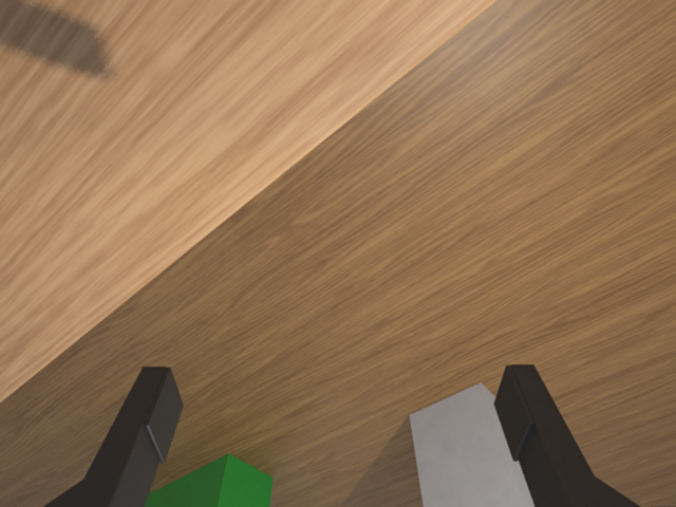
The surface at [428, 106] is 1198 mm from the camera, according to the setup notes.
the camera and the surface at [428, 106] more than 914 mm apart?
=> yes
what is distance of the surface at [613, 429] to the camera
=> about 2123 mm
